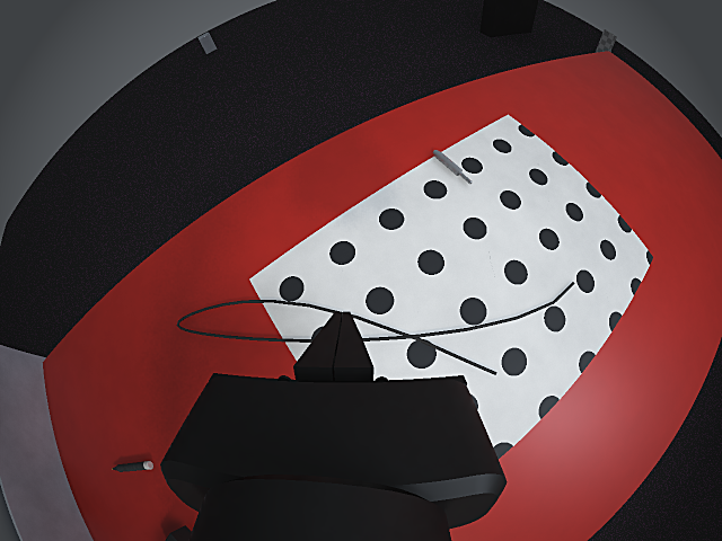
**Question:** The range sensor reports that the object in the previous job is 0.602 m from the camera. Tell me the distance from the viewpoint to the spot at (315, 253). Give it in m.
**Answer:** 0.278 m from the camera.

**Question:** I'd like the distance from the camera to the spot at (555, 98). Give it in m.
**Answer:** The camera is 0.337 m from the spot at (555, 98).

